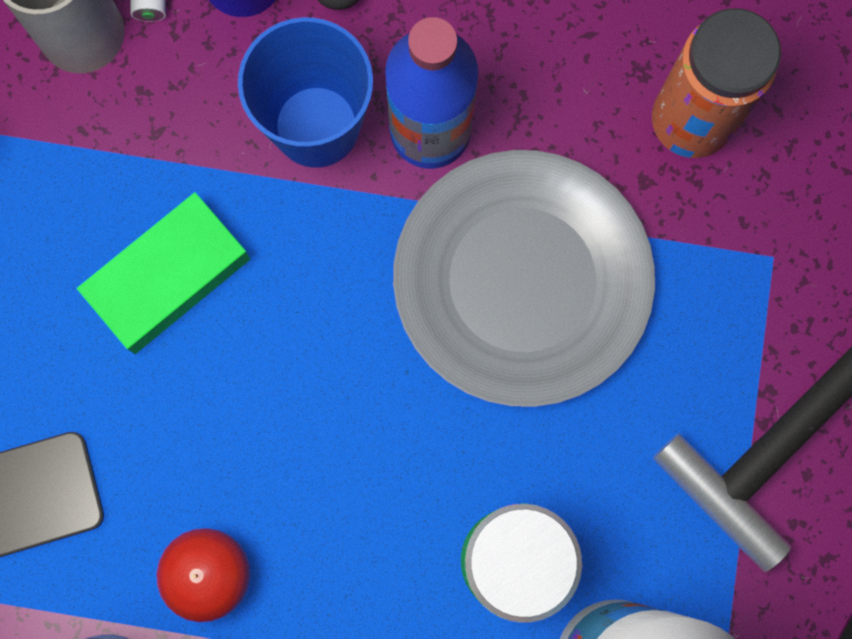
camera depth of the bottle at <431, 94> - 84.7cm
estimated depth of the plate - 96.7cm
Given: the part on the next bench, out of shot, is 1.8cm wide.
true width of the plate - 19cm
